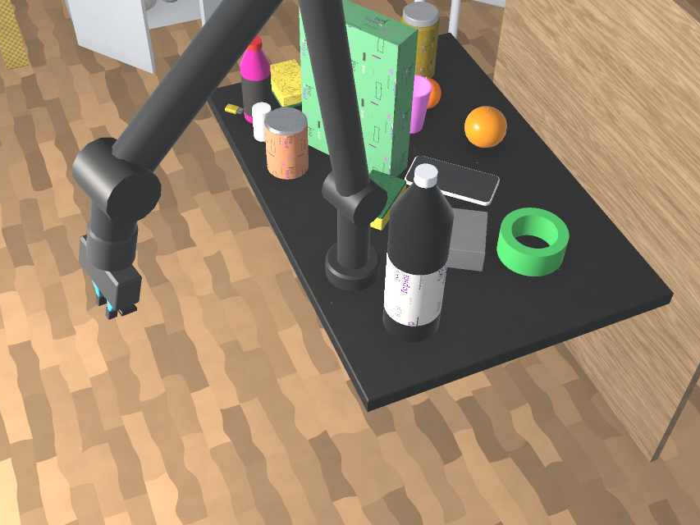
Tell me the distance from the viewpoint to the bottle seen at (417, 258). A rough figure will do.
Its depth is about 4 feet.
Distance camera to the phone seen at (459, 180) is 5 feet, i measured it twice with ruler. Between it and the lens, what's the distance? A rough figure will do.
The answer is 5 feet.
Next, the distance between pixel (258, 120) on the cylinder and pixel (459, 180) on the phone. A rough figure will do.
It comes to 1 foot.
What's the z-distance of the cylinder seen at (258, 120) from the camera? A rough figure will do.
Depth: 5 feet.
